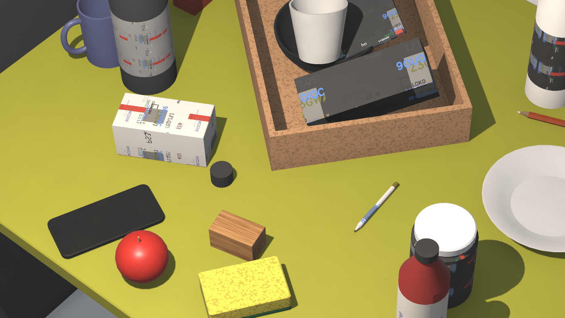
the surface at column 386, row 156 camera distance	200 cm
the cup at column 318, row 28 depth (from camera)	199 cm
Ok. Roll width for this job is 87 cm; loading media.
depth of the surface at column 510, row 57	213 cm
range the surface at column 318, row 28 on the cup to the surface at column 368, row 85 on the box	12 cm
